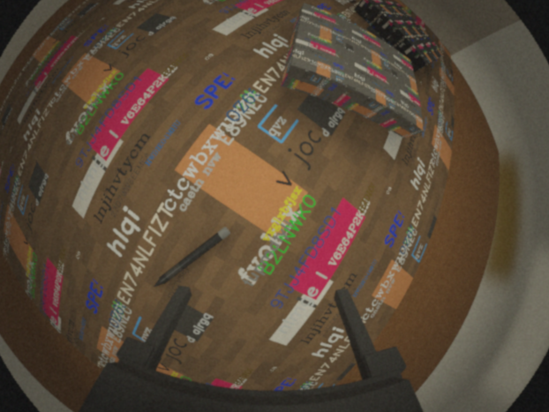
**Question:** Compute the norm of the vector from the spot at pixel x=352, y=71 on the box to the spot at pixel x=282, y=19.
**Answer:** ~15.8 cm.

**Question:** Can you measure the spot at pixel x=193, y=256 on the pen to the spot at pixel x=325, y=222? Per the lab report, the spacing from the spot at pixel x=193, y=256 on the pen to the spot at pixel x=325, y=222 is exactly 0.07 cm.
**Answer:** I think there's been a mix-up: it looks like 14.7 cm, not 0.07 cm.

